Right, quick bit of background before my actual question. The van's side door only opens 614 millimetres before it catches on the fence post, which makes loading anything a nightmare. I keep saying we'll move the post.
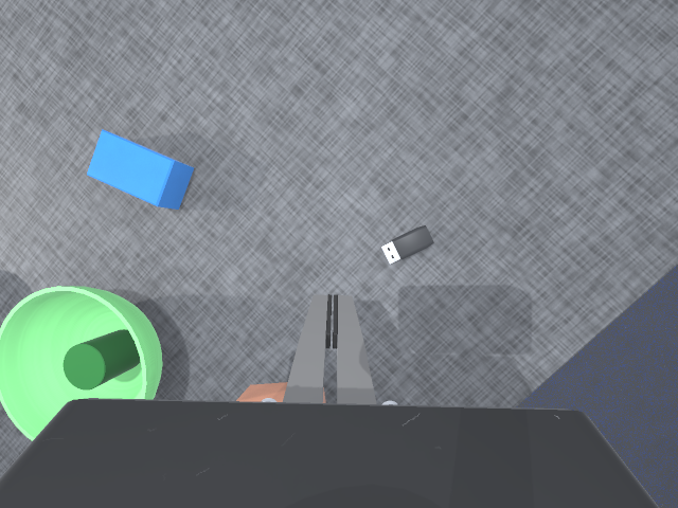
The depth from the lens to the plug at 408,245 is 235 millimetres.
